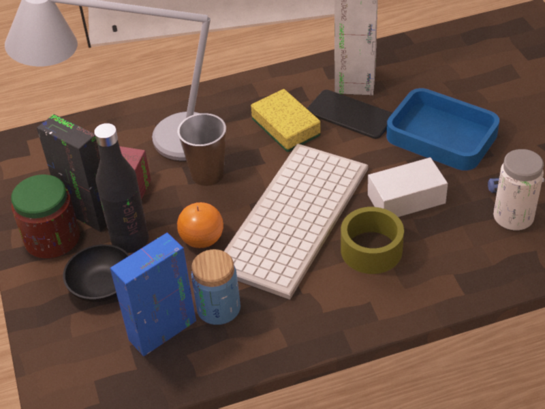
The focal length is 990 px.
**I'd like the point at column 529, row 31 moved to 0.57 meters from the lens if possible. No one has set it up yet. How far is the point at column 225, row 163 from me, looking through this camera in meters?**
1.67 meters

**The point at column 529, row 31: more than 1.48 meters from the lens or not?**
yes

